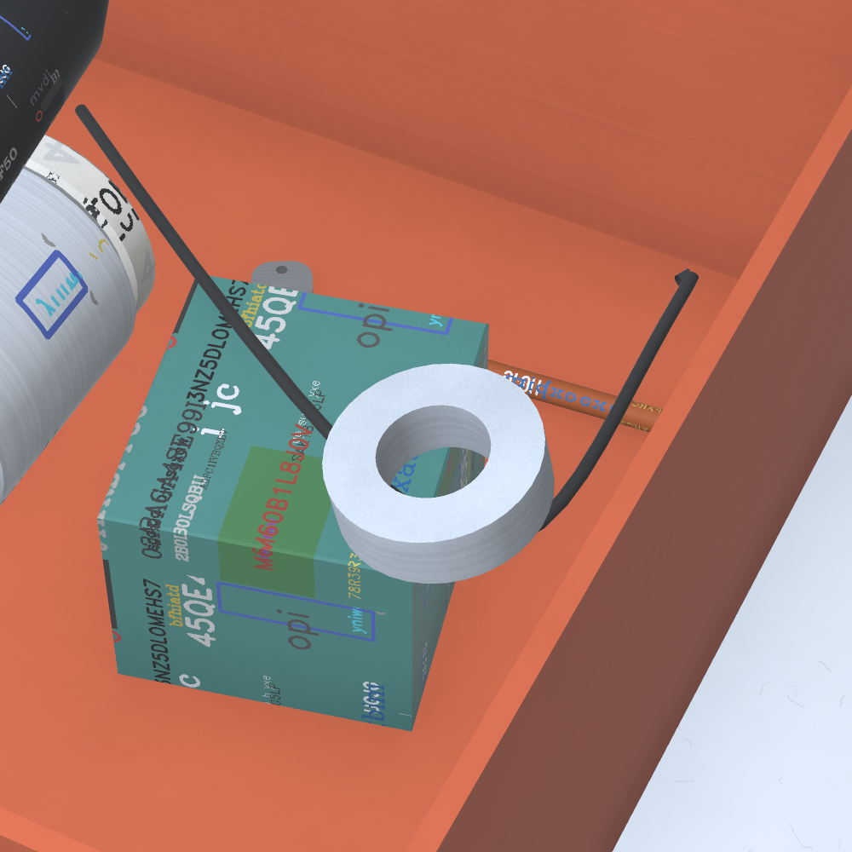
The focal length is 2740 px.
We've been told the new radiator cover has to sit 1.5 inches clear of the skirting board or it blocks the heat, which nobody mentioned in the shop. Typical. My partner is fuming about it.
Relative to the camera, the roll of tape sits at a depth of 28.7 inches.
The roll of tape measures 2.4 inches across.
